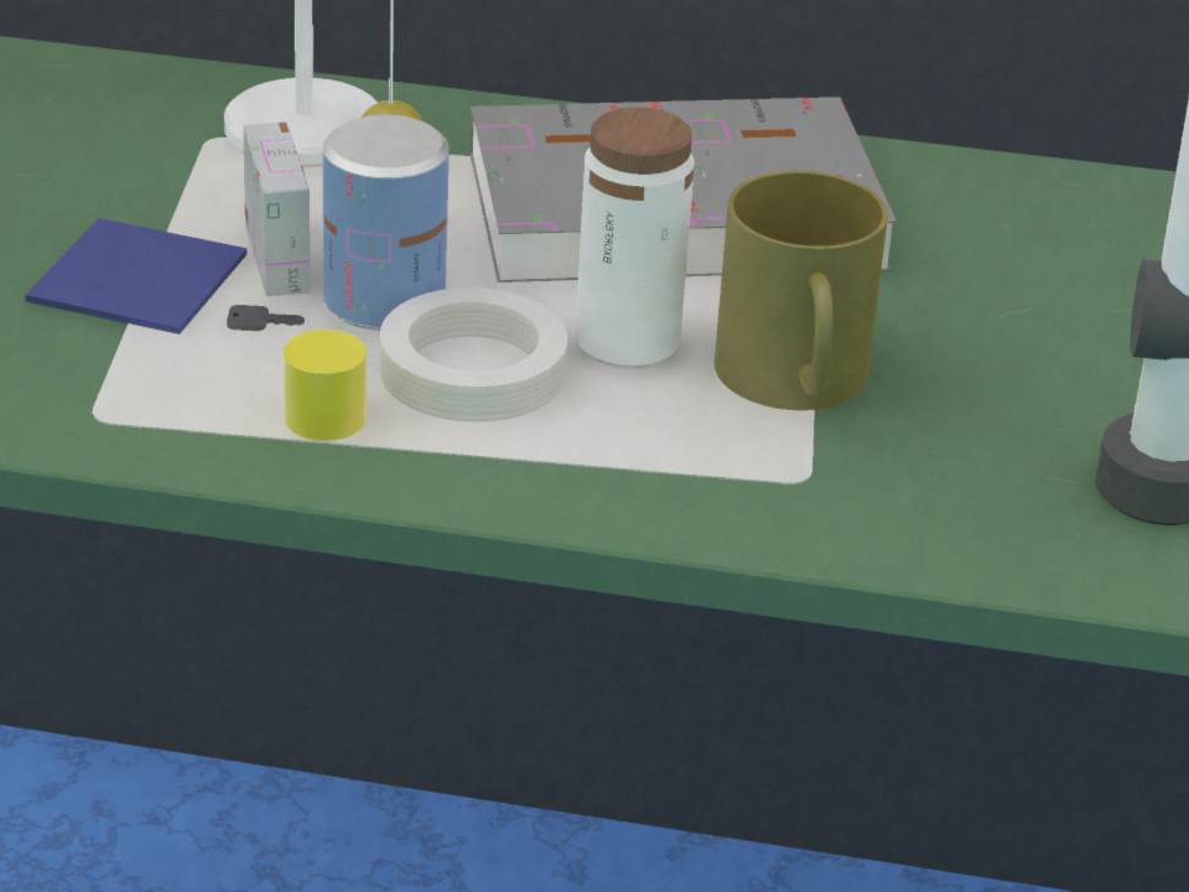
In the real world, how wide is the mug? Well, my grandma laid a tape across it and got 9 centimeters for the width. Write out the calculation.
Physical span: about 9.0 cm (as stated)
There's nothing to calculate: the width is 9.0 cm.
